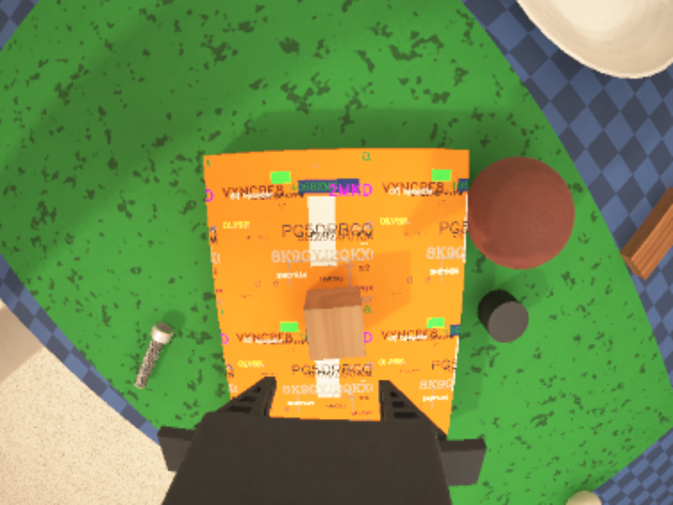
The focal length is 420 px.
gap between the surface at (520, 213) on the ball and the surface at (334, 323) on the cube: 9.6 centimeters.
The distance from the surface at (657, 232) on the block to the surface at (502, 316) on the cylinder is 12.3 centimeters.
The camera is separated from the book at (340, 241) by 20.3 centimeters.
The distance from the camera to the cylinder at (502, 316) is 22.3 centimeters.
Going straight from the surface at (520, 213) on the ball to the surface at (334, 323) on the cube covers 9.6 centimeters.
